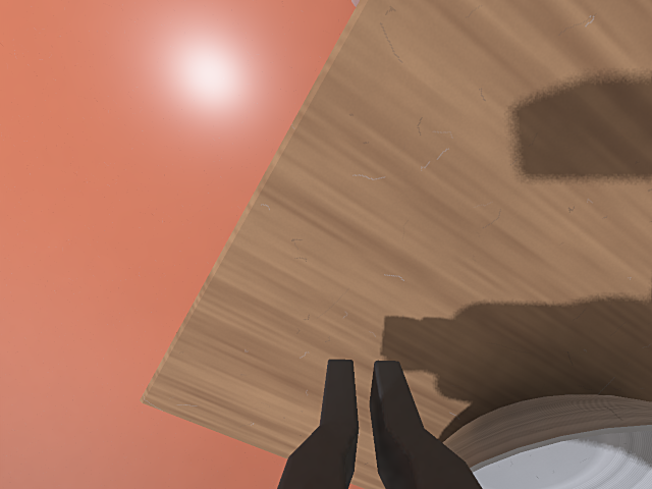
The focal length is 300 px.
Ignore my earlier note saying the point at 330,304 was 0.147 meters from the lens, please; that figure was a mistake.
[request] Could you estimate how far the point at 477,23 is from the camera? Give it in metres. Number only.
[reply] 0.083
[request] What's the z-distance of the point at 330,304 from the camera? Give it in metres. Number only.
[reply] 0.125
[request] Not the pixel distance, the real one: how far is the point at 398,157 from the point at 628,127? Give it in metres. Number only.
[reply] 0.07
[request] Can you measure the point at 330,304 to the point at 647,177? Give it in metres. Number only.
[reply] 0.117
